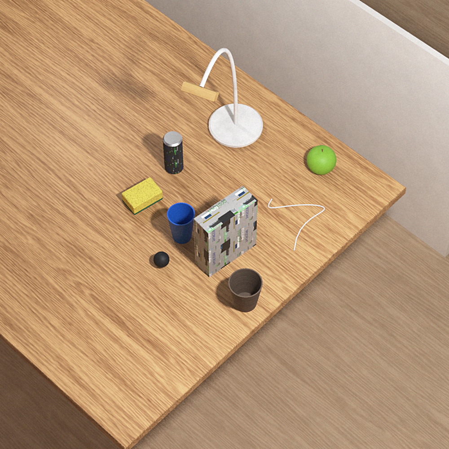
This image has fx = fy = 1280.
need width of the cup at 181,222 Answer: 0.06 metres
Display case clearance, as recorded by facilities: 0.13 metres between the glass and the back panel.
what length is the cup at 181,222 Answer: 0.11 metres
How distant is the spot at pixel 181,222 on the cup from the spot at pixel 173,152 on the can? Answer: 0.19 metres
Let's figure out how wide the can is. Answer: 0.05 metres
